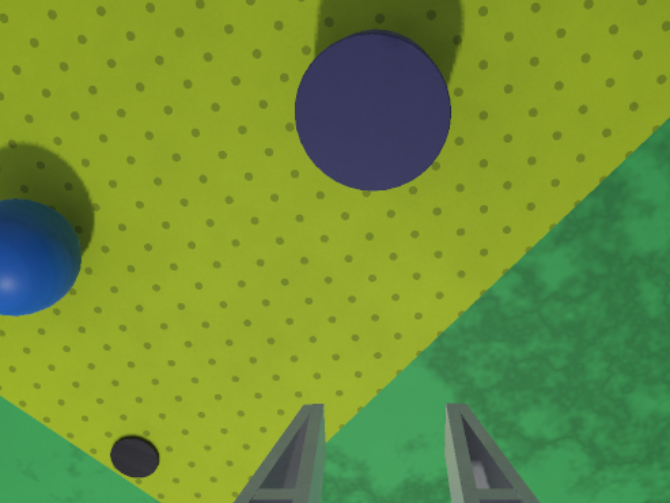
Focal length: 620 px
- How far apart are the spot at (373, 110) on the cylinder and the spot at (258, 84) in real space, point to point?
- 53 millimeters
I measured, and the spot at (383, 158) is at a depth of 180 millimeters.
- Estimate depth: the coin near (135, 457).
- 270 millimeters
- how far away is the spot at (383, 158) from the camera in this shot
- 180 millimeters
